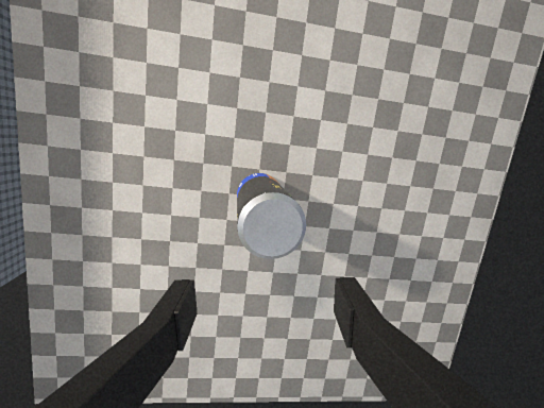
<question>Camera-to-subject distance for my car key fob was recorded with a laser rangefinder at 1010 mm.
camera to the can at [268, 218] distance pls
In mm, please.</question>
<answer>211</answer>
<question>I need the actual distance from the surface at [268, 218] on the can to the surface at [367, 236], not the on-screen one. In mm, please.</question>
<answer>209</answer>
